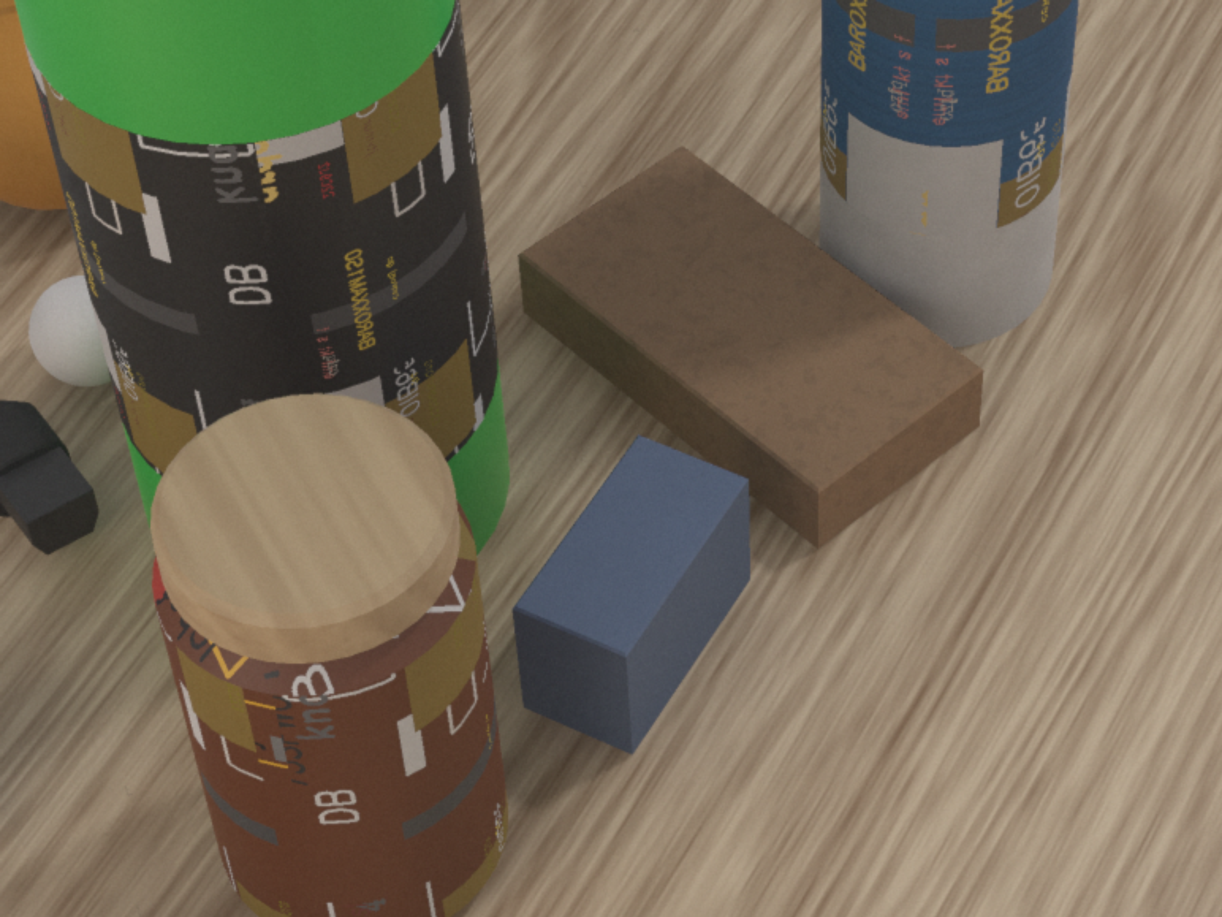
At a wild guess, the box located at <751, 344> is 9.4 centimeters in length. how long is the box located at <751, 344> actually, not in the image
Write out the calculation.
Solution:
Depth ≈ 77.3 cm
Edge pixels: (587, 207), (916, 472)
Size in pixels = √((916 − 587)² + (472 − 207)²) = 422 px
Focal length ≈ 3150 px
Actual size = depth × size in pixels / focal length = 77.3 × 422 / 3150 = 10.4 cm
